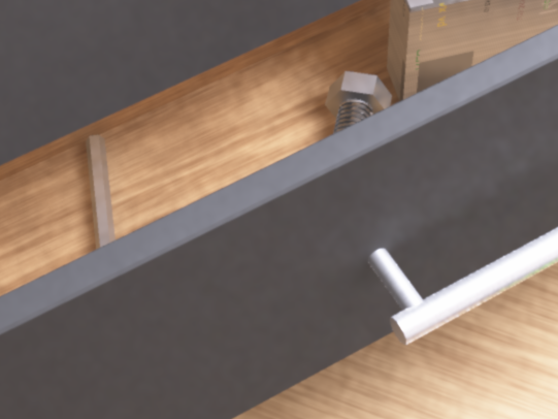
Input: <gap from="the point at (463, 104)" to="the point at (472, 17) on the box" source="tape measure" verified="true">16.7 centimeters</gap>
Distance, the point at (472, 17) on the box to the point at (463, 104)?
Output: Straight-line distance, the point at (472, 17) on the box to the point at (463, 104): 16.7 centimeters.
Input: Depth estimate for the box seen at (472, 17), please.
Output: Relative to the camera, the box seen at (472, 17) sits at a depth of 64.7 centimeters.
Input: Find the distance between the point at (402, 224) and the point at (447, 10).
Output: Straight-line distance, the point at (402, 224) to the point at (447, 10): 14.6 centimeters.
